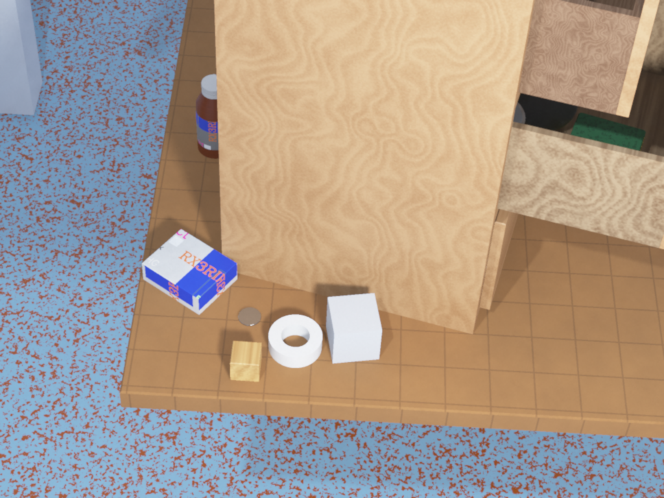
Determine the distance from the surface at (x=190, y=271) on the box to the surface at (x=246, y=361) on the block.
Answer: 0.14m
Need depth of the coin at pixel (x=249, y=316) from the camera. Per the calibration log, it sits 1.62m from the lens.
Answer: 1.62m
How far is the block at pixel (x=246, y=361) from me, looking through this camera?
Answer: 1.54m
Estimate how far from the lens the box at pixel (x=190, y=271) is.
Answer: 1.62m
